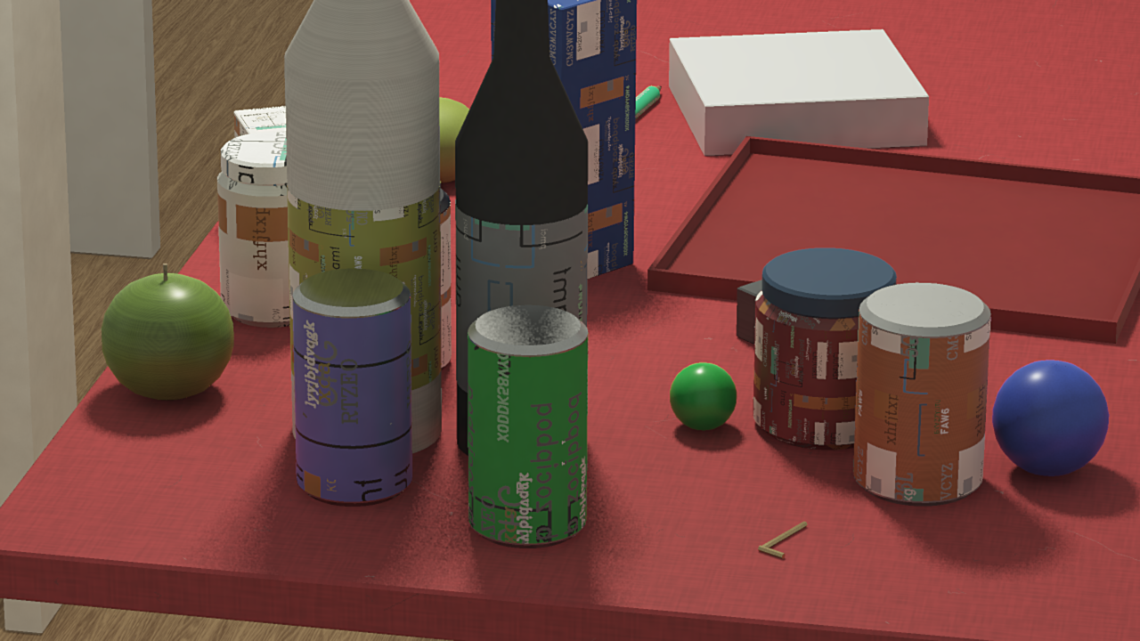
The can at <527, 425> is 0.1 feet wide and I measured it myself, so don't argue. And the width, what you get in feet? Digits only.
0.1

